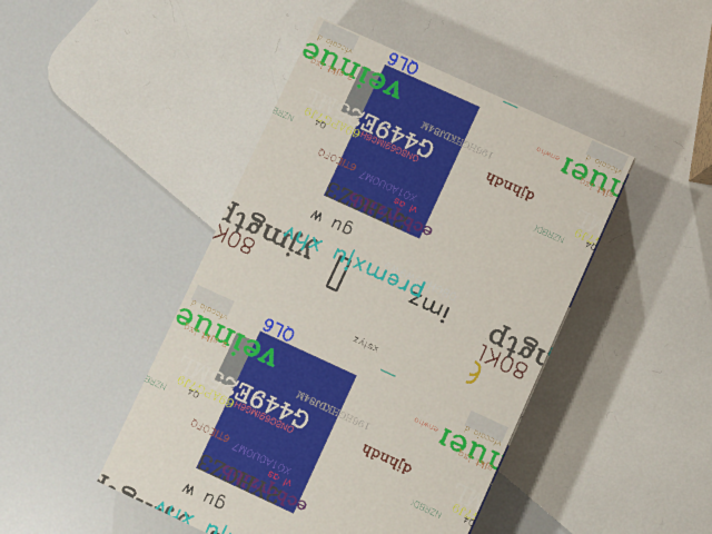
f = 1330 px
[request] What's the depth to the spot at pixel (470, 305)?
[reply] Approximately 20.2 inches
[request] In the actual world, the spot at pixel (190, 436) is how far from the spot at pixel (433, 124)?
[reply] Approximately 6 inches
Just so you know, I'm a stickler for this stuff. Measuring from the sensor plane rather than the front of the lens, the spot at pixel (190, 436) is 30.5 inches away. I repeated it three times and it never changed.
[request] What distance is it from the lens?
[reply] 30.5 inches
